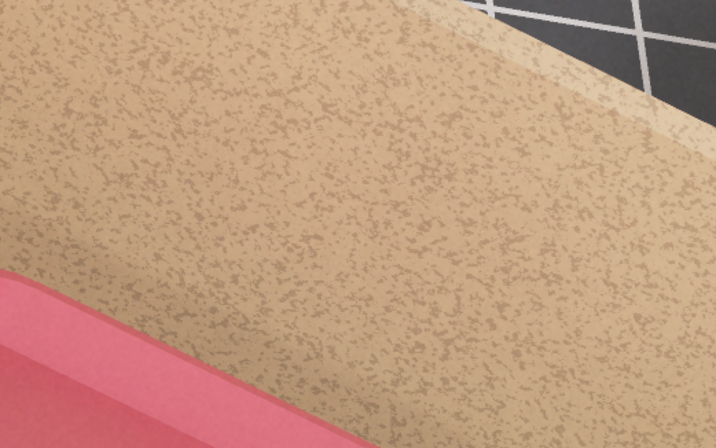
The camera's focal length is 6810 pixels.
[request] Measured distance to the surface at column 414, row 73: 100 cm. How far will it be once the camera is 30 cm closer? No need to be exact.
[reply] 70 cm.
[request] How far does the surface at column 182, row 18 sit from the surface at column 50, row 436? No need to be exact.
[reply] Approximately 7 cm.
